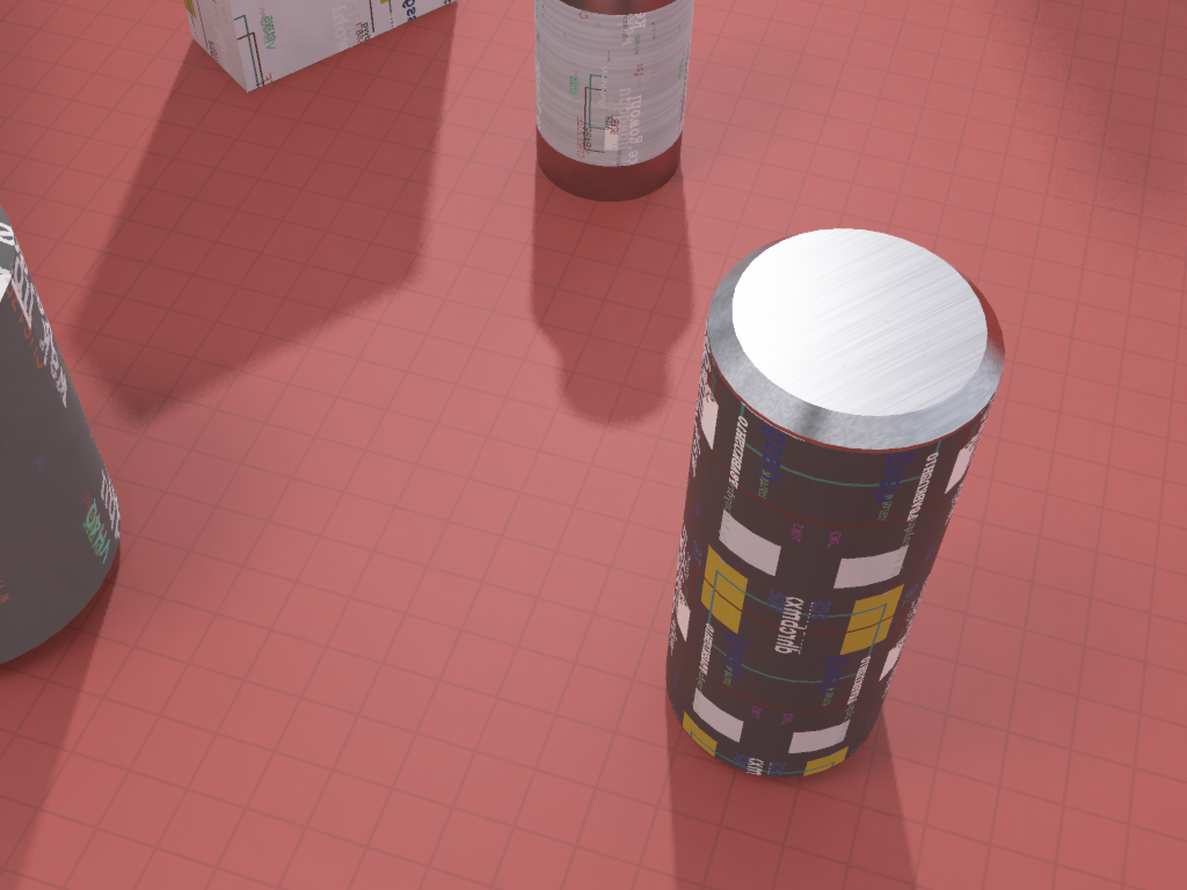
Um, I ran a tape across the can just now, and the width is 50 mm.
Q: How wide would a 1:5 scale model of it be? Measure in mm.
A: 10 mm
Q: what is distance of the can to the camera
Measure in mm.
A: roughly 255 mm
